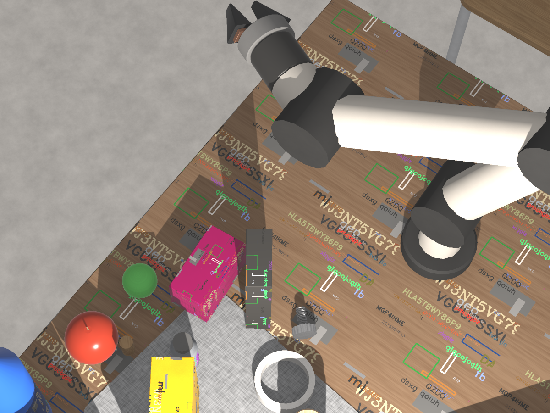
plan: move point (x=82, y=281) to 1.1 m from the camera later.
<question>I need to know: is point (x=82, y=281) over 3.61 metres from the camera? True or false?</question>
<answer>false</answer>
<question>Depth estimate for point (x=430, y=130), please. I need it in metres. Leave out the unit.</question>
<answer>1.38</answer>
